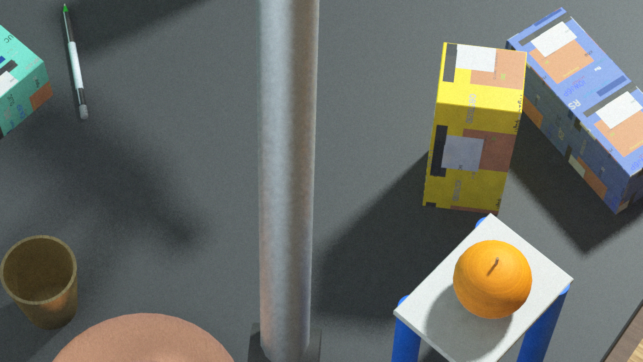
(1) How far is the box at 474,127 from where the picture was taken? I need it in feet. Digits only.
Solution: 4.6
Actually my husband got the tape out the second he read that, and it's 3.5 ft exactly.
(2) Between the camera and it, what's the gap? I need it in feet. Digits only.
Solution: 3.5
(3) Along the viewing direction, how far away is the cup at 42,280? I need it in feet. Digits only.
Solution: 3.7
